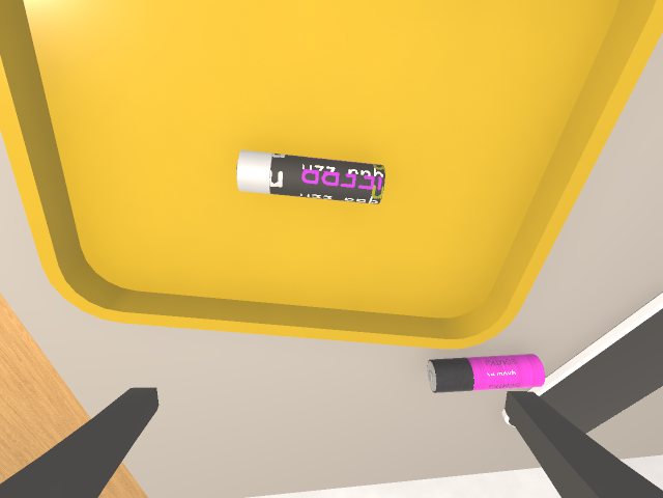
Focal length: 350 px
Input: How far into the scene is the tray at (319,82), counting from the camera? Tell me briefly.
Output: Along the camera's viewing axis, the tray at (319,82) is 0.151m out.
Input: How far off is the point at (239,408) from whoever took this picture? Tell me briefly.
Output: The distance between the lens and the point at (239,408) is 0.259m.
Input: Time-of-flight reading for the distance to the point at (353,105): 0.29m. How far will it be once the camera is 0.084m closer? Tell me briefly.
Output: That comes to 0.206m.
